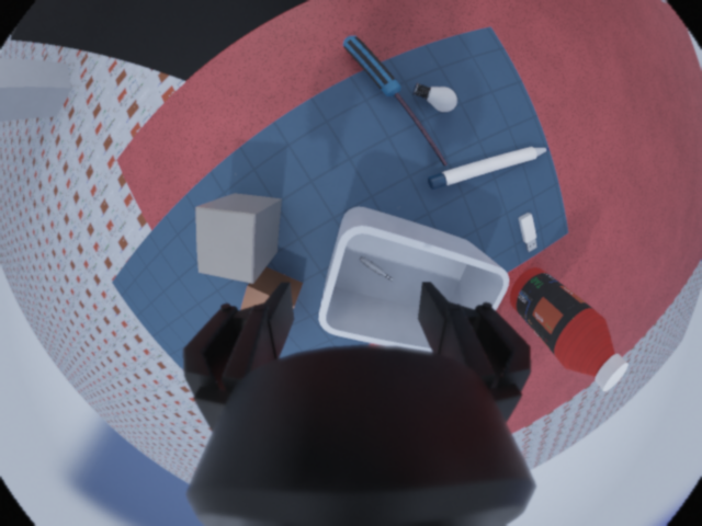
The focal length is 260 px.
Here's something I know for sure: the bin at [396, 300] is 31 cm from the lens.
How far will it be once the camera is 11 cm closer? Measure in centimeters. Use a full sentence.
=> Going by the figure you gave, it's 20 cm.
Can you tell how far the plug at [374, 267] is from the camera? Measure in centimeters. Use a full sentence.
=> The distance from the camera to the plug at [374, 267] is 28.4 cm.
